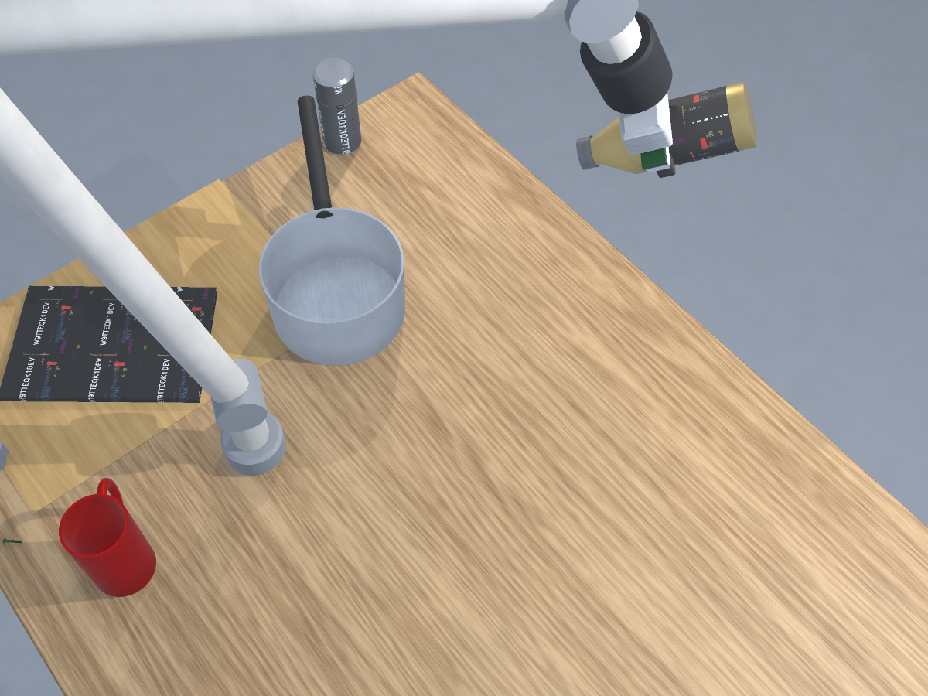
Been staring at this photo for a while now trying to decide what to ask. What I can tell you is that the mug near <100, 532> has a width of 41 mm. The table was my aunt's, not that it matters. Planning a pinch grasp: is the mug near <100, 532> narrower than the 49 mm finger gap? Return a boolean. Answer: true
